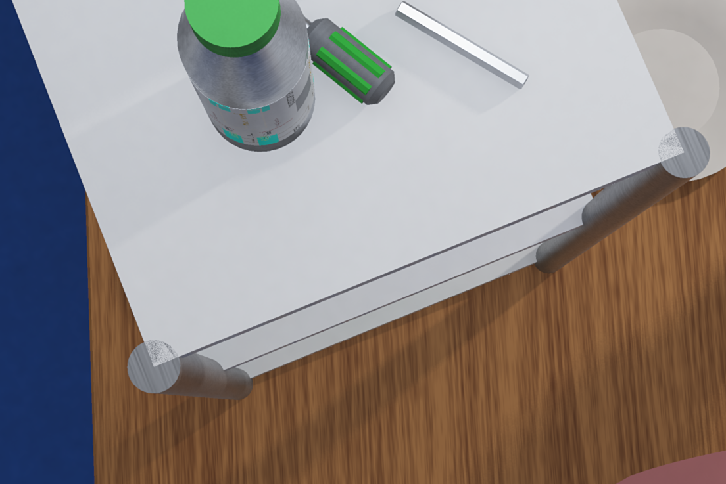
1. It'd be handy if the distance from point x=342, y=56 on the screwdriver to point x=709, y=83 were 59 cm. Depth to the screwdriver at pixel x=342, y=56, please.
57 cm
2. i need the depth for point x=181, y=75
58.8 cm
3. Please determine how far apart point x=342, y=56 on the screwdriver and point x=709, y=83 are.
50.8 cm
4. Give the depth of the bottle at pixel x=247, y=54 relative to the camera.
45.6 cm
